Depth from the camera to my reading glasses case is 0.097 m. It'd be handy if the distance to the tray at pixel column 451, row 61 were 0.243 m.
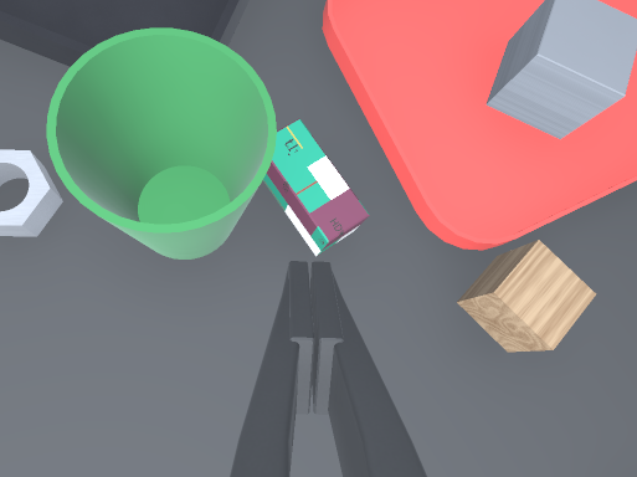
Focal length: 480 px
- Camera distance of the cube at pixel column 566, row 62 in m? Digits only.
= 0.262
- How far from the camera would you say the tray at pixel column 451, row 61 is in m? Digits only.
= 0.312
